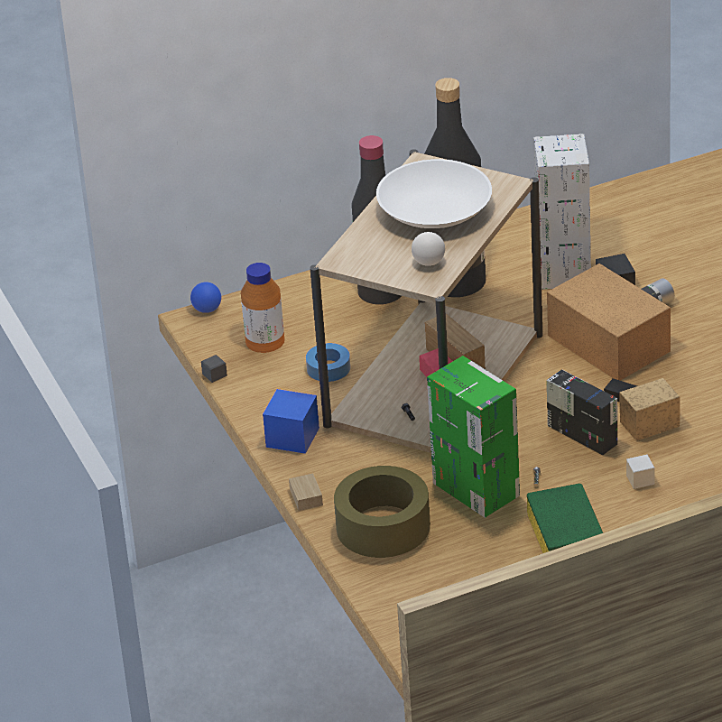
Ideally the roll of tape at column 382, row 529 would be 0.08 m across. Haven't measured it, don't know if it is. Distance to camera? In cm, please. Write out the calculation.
Actual span ≈ 11.0 cm
Endpoints: (334, 514), (429, 508)
Apparent span = √((429 − 334)² + (514 − 508)²) = 95 px
Focal length ≈ 3040 px
Distance = focal length × actual span / apparent span = 3040 × 11.0 / 95 = 352.0 cm
